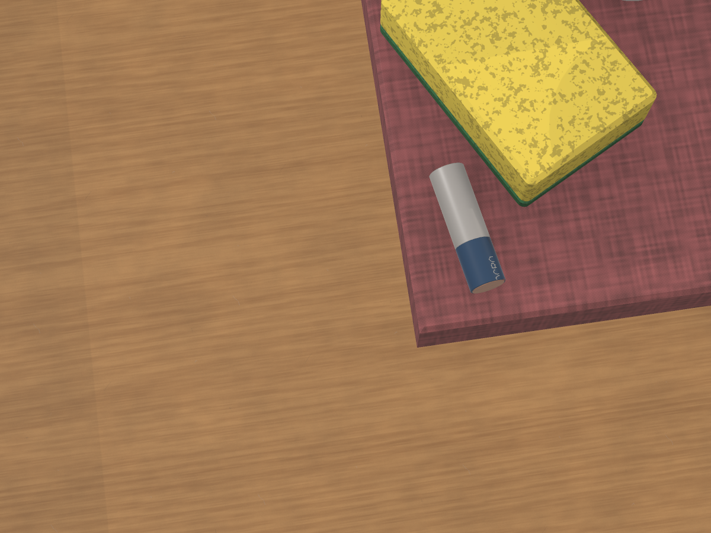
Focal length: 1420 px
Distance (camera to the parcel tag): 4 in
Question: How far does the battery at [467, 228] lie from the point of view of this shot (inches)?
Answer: 21.4 in

